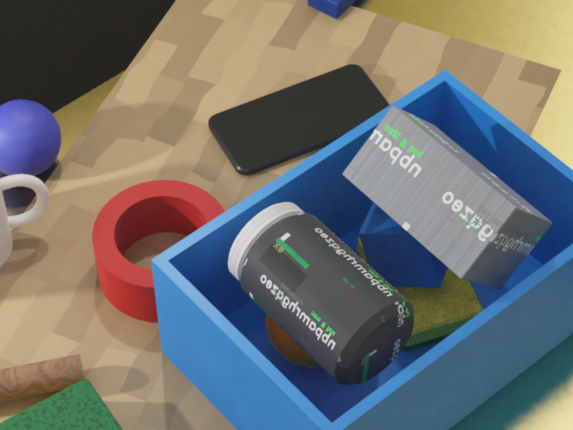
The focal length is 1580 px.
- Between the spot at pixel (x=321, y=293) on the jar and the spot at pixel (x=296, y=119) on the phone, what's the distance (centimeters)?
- ~32.7 centimeters.
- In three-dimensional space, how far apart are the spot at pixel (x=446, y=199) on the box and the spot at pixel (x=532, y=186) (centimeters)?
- ~13.4 centimeters.
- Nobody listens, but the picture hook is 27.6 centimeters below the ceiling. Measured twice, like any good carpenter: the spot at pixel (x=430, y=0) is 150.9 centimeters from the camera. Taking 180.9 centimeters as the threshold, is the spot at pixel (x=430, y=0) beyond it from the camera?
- No.
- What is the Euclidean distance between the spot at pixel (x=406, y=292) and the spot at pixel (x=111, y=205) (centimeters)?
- ~25 centimeters.
